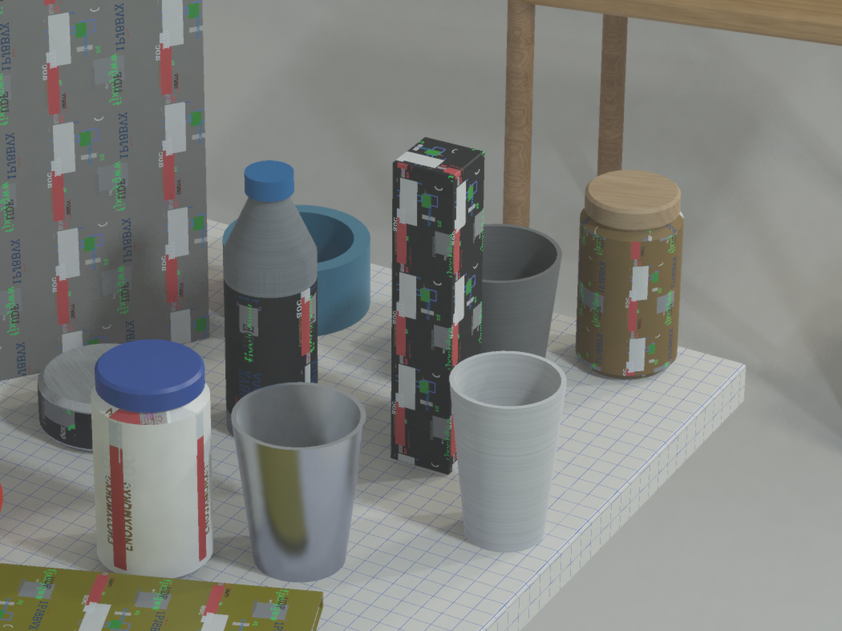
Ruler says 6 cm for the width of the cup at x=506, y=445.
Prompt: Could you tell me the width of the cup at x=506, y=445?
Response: Measured across, the cup at x=506, y=445 comes to 6 cm.

